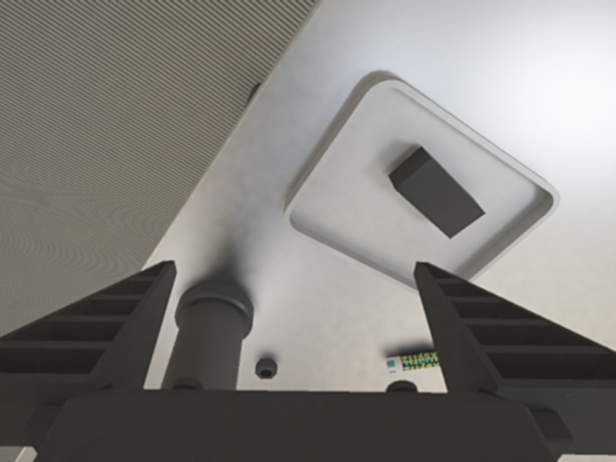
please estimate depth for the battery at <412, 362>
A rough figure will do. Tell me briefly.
Along the camera's viewing axis, the battery at <412, 362> is 19 inches out.
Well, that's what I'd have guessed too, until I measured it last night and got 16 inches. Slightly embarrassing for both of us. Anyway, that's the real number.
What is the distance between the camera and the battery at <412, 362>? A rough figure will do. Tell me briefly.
Relative to the camera, the battery at <412, 362> sits at a depth of 16 inches.
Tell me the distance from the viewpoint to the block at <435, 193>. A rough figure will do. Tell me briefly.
The distance between the lens and the block at <435, 193> is 11 inches.
